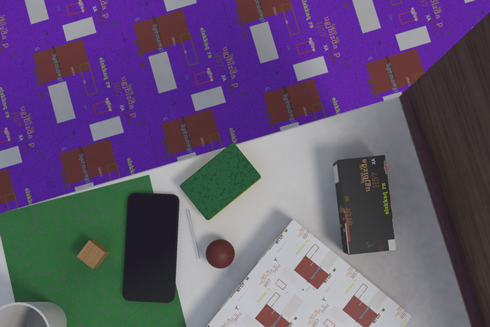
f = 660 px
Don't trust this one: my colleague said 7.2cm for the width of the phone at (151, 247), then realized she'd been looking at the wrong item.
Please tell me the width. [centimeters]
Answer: Roughly 7.8cm.
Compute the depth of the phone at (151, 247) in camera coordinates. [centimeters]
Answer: Roughly 97.7cm.
